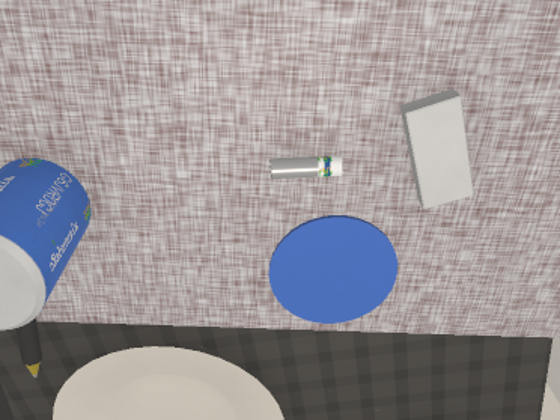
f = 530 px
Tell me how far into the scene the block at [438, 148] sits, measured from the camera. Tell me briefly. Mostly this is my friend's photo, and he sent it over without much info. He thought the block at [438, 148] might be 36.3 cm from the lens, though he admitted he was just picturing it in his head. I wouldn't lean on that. About 36.8 cm.
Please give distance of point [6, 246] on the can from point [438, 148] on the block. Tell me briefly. Straight line: 27.7 cm.
